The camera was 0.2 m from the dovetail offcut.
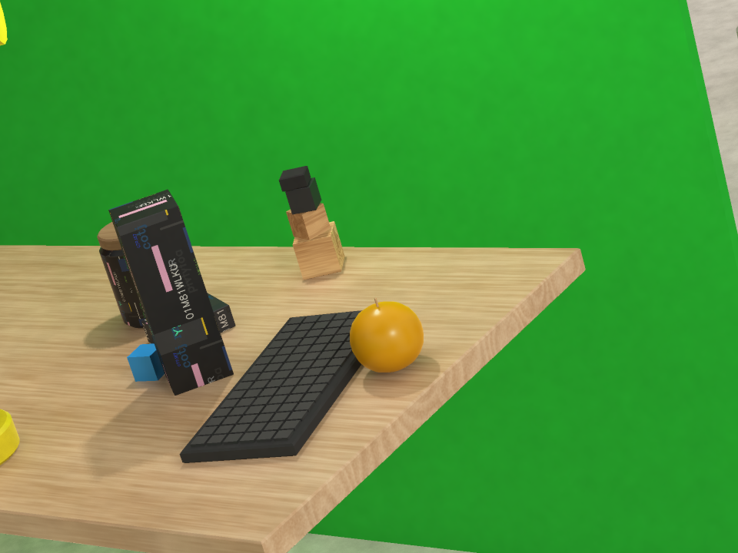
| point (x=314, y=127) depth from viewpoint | 2.87 m |
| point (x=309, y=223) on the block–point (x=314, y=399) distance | 0.39 m |
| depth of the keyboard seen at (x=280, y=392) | 2.11 m |
